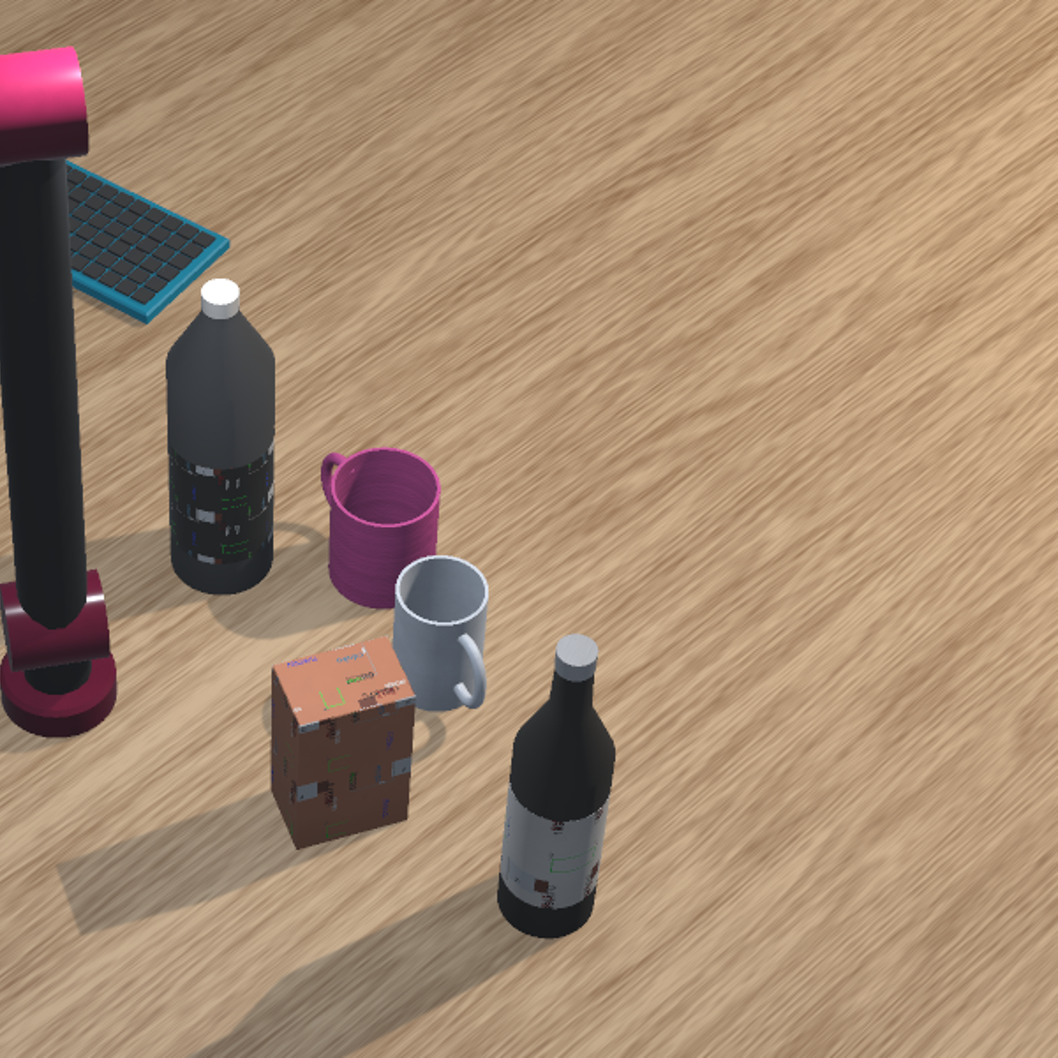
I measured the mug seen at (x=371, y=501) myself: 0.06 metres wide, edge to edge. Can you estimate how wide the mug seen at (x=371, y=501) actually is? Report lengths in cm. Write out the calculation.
Actual span = 6.0 cm (given)
Answer: 6.0 cm
